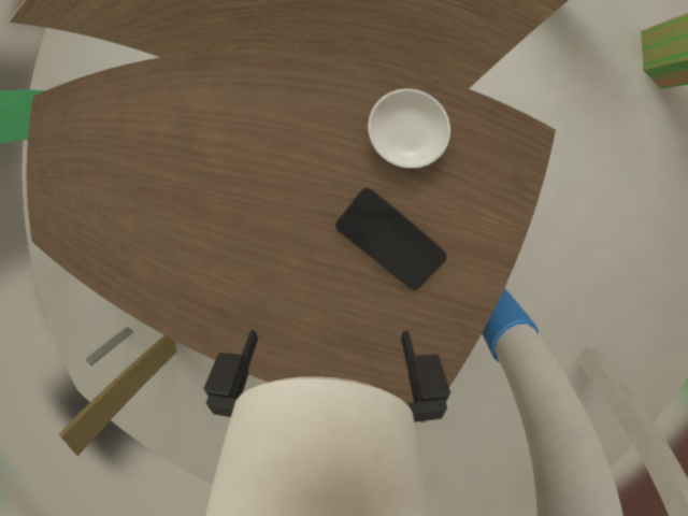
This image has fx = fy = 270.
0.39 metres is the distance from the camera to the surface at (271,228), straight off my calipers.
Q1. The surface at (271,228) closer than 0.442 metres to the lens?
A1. yes

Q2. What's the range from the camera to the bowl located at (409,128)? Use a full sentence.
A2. The camera sees the bowl located at (409,128) at a depth of 0.313 metres.

